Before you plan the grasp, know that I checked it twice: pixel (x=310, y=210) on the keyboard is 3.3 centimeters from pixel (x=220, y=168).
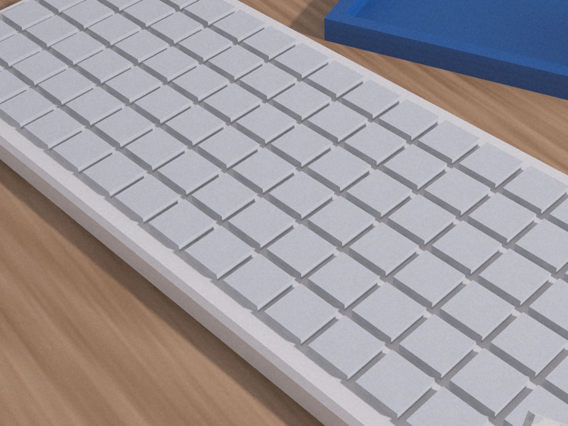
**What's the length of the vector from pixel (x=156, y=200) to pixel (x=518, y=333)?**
10.4 centimeters

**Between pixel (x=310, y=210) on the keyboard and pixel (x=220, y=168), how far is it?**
3.3 centimeters

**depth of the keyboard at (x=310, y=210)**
26.5 centimeters

